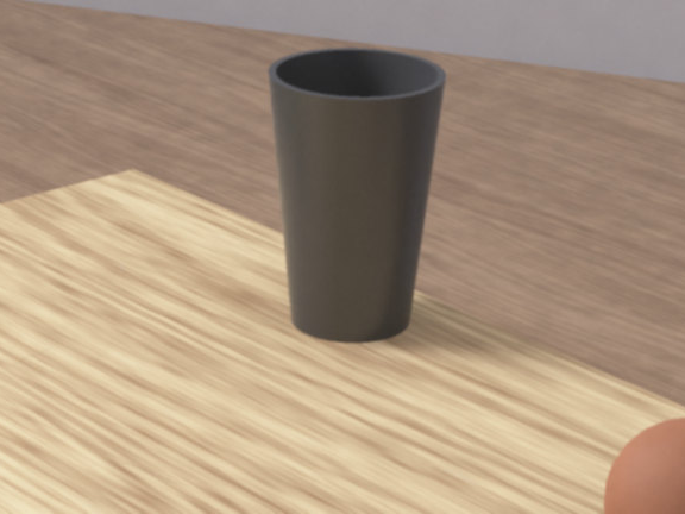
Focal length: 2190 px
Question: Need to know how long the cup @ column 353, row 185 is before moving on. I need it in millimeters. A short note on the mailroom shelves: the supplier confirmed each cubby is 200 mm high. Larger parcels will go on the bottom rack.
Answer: Approximately 126 mm.

